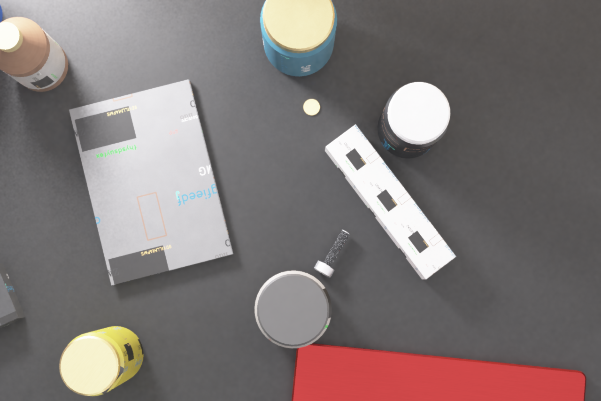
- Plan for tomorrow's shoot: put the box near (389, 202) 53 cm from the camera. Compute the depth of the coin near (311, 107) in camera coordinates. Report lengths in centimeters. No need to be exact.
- 115 cm
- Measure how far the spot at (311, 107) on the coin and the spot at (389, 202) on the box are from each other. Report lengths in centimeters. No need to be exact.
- 15 cm
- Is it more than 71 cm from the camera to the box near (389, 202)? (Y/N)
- Y
